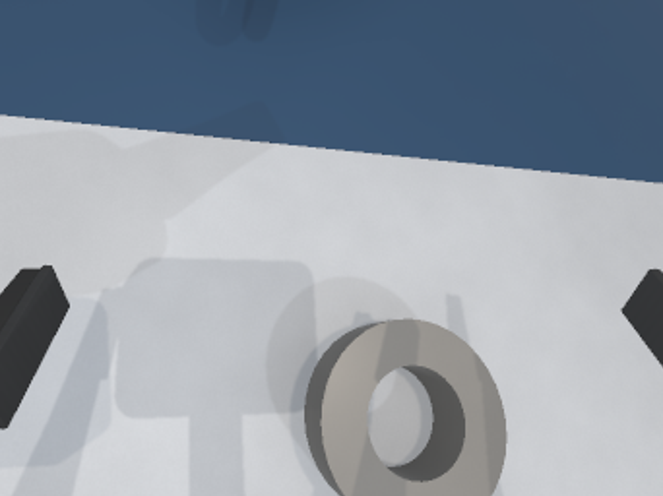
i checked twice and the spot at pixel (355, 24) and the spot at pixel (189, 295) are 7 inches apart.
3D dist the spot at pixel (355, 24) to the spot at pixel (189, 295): 7 inches.
